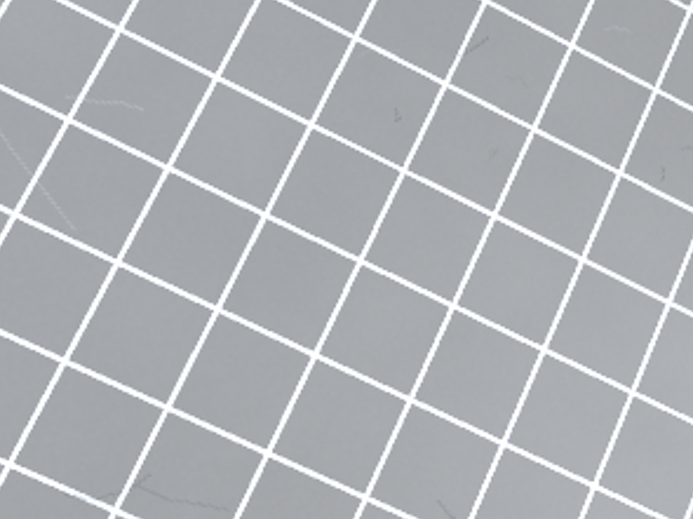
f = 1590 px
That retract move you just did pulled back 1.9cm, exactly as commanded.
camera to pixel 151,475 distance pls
23.2cm.

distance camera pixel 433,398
23.9cm.

